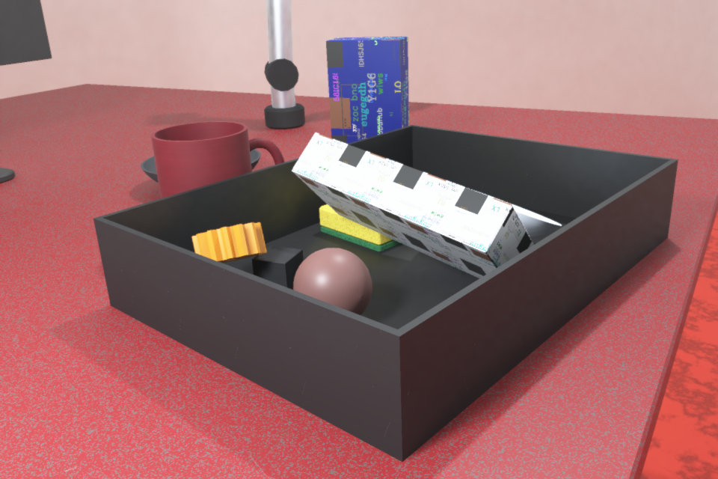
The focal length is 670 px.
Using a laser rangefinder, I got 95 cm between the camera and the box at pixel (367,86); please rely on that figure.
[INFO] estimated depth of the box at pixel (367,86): 95 cm.
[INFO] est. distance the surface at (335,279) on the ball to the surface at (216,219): 22 cm.
